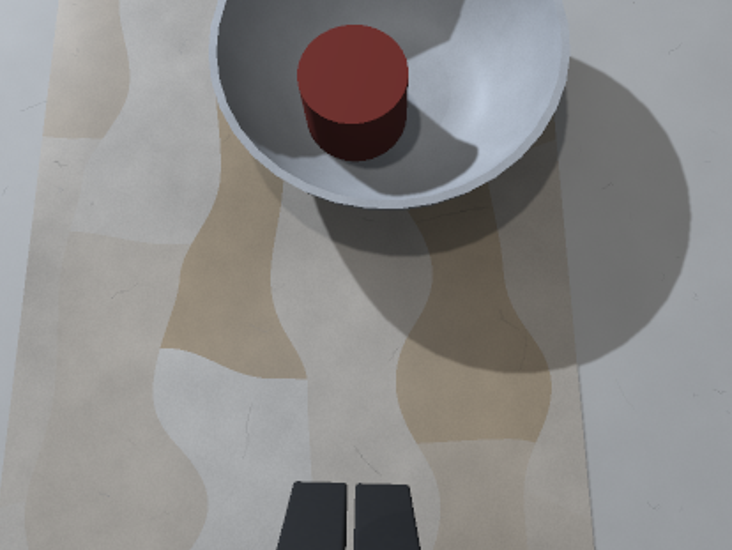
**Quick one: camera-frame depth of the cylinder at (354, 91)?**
0.27 m

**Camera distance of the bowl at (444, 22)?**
0.312 m

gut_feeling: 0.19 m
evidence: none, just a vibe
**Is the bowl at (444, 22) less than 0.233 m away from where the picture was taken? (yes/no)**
No

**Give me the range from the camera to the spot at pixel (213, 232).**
0.299 m

